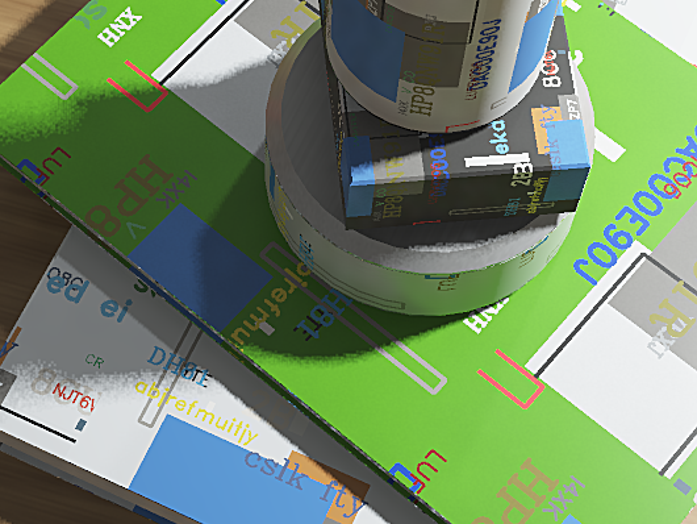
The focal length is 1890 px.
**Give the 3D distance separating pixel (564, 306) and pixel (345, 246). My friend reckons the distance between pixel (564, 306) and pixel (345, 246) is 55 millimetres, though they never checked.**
~67 millimetres

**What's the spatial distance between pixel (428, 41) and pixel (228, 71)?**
~128 millimetres

